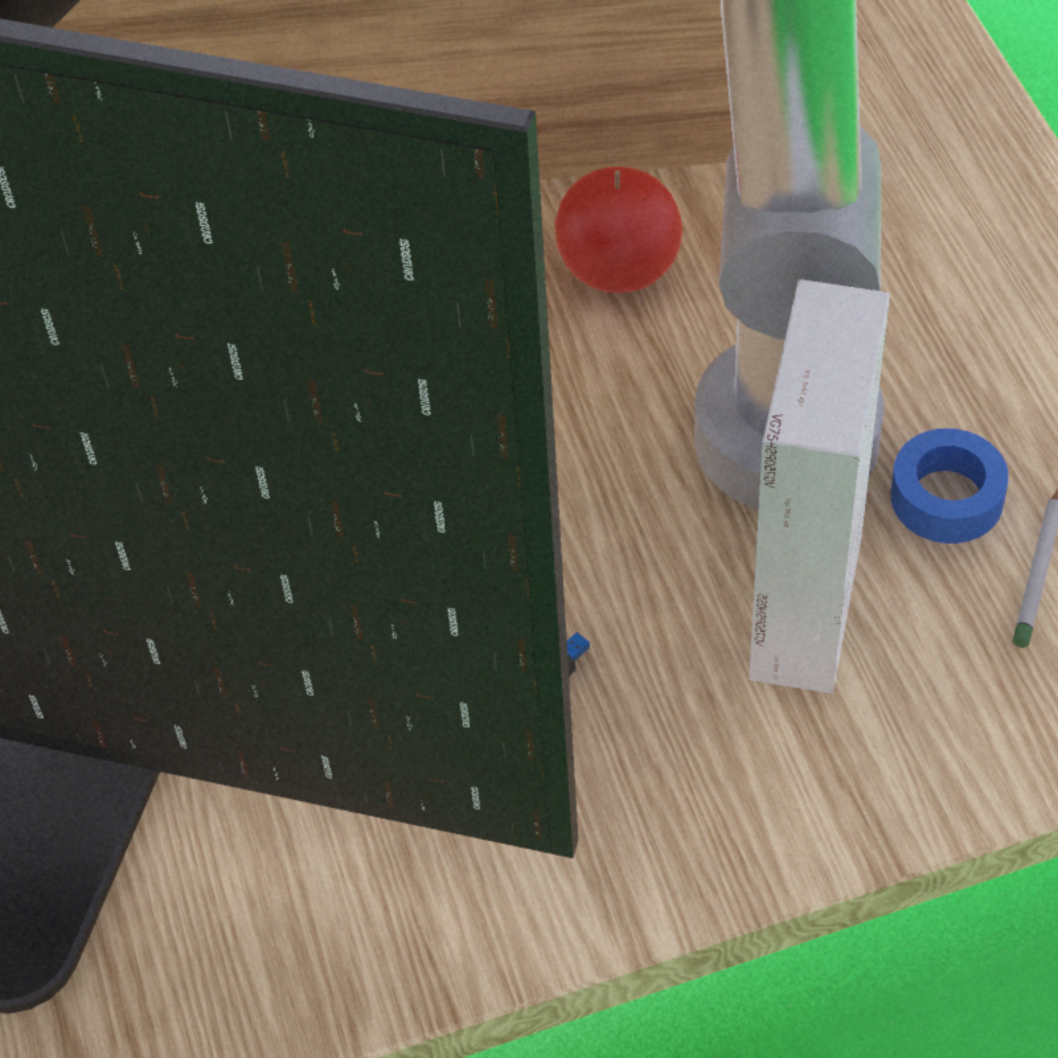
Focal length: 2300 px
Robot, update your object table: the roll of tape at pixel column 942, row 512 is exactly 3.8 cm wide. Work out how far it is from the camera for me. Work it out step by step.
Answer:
Real size: about 3.8 cm, as given
Edges: (893, 476), (1006, 495)
Apparent size = sqrt((1006 - 893)^2 + (495 - 476)^2) = 115 px
Distance = focal length * real size / apparent size = 2300 * 3.8 / 115 = 76.0 cm
